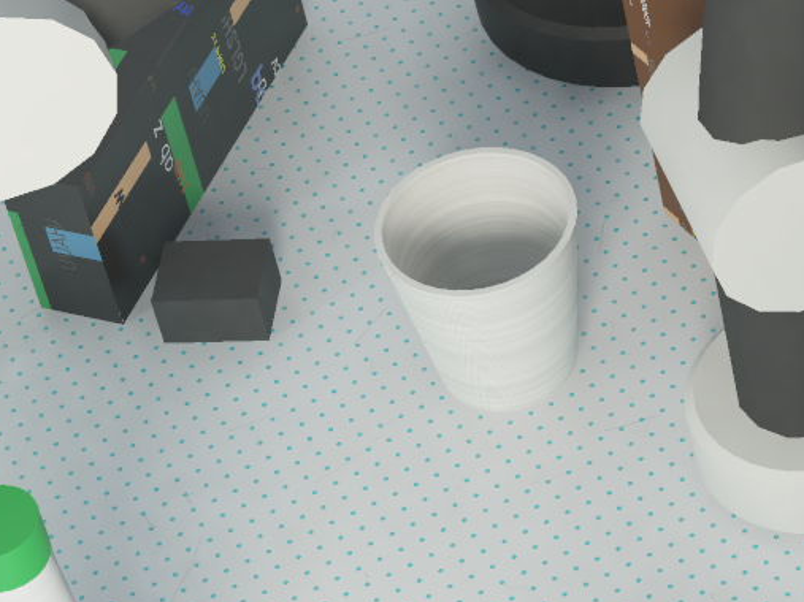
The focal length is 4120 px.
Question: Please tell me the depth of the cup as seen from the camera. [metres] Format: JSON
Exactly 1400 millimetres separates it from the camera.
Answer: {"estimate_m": 1.4}

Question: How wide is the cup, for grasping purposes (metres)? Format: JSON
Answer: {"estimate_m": 0.06}

